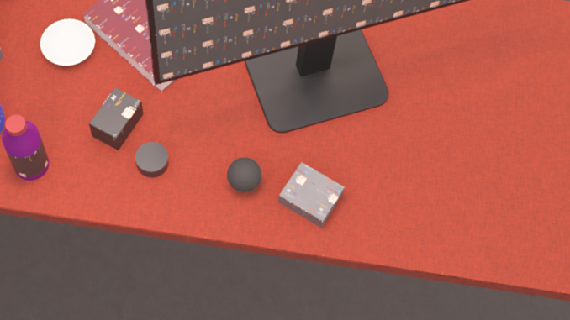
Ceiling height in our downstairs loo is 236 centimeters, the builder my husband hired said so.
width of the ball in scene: 5 centimeters
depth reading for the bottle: 150 centimeters
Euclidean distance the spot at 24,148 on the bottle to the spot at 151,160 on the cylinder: 21 centimeters
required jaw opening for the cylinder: 5 centimeters
